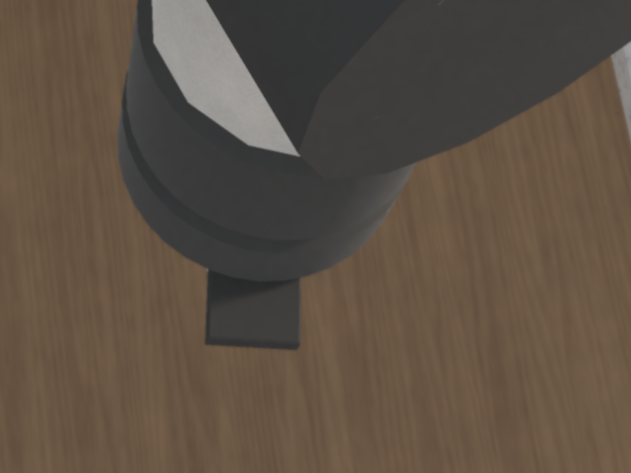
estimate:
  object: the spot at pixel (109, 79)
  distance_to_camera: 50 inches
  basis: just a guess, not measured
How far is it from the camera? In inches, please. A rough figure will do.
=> 62
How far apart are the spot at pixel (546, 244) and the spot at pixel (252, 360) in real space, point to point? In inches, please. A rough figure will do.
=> 14
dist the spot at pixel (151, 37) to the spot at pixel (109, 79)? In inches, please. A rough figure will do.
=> 52
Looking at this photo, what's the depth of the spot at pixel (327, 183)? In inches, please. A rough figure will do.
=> 11
